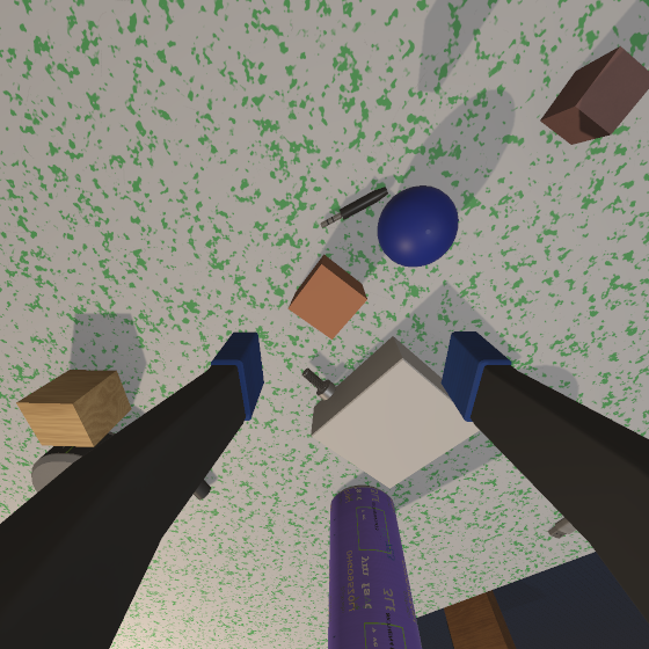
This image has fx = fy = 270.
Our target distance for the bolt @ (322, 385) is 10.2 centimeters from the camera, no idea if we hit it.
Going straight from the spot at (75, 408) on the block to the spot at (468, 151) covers 30.5 centimeters.
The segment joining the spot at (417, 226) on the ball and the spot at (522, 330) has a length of 13 centimeters.
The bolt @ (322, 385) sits 21.1 centimeters from the camera.
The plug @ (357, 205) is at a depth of 16 centimeters.
